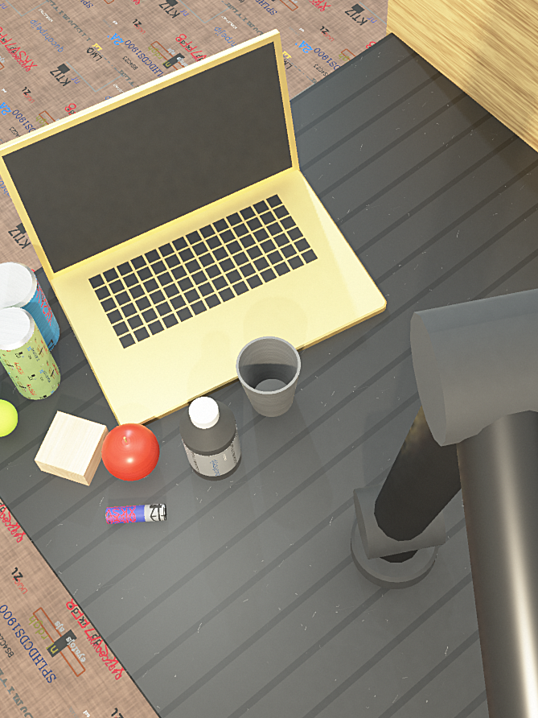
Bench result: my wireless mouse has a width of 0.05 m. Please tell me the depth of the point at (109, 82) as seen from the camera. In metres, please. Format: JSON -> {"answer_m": 2.622}
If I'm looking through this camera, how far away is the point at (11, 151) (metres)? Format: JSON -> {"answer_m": 1.156}
